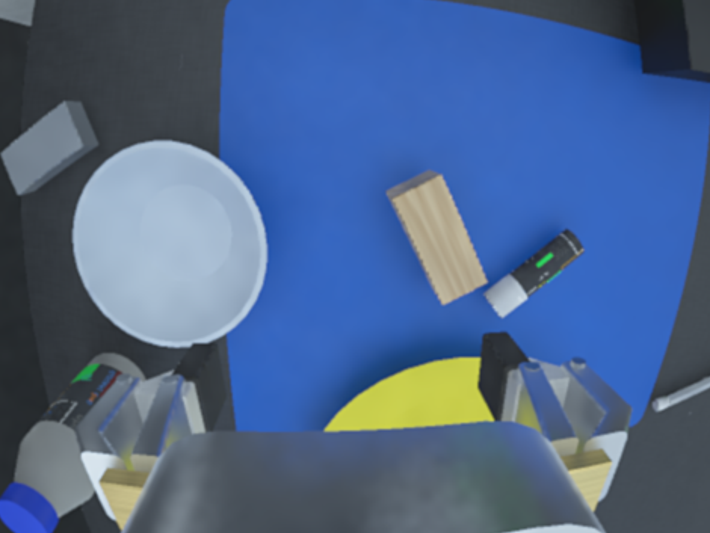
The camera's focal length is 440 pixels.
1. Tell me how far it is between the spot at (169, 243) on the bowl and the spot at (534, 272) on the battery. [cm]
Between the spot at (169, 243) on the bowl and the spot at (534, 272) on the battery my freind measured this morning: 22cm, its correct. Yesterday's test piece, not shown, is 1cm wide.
22 cm.
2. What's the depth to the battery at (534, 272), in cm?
Roughly 25.2 cm.
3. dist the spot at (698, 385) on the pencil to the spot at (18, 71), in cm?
Roughly 90.4 cm.
